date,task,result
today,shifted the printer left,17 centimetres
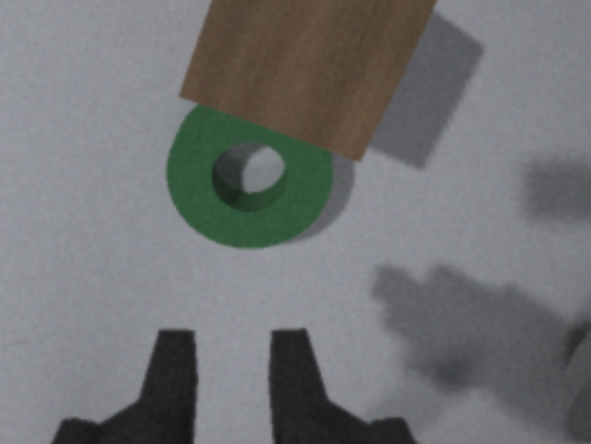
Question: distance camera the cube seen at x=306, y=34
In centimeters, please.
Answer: 13.5 centimetres.

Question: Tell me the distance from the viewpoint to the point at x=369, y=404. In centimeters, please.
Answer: 30.9 centimetres.

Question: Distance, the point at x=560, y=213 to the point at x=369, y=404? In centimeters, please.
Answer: 17.2 centimetres.

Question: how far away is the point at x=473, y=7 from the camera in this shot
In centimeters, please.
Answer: 19 centimetres.

